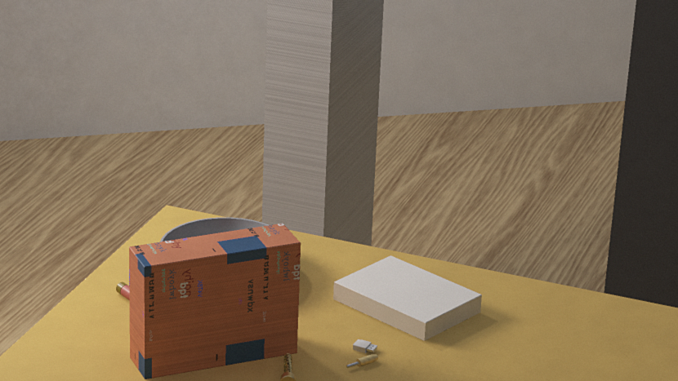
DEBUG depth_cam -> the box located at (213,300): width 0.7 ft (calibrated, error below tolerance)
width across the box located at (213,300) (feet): 0.7
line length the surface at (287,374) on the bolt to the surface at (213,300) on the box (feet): 0.4
